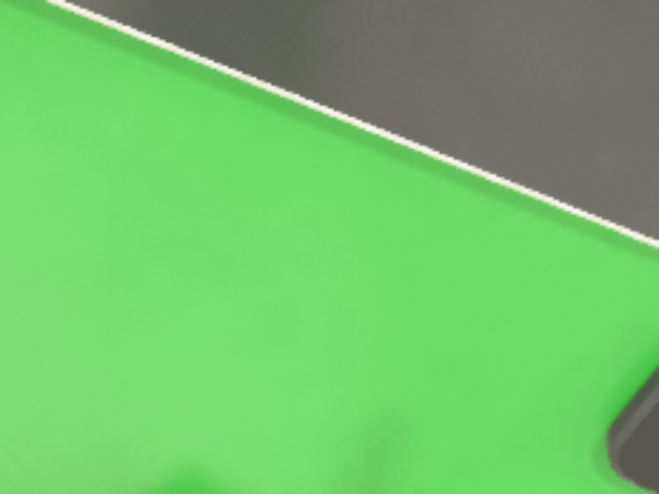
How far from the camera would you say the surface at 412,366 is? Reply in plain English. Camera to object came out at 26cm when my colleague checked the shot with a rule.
The depth is 26cm.

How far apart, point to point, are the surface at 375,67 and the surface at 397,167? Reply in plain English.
It comes to 3cm.

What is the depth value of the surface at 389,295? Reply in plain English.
The camera is 25cm from the surface at 389,295.

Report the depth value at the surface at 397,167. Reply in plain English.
23cm from the camera.

